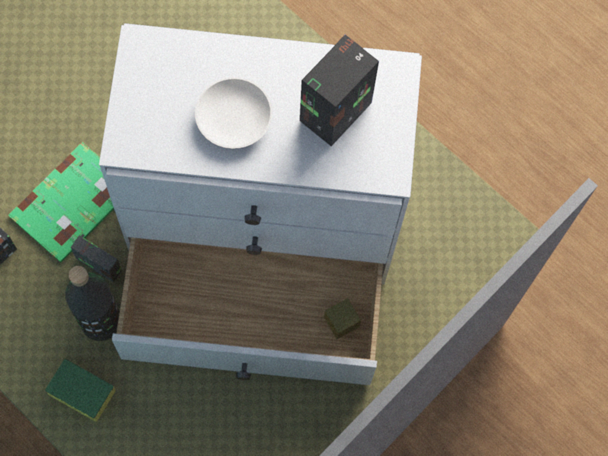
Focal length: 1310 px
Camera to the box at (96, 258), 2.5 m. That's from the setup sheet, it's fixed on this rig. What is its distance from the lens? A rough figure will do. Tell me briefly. In camera coordinates, the box at (96, 258) has a depth of 2.5 m.
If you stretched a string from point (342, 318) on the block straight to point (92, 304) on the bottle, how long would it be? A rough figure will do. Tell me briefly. Going straight from point (342, 318) on the block to point (92, 304) on the bottle covers 0.5 m.
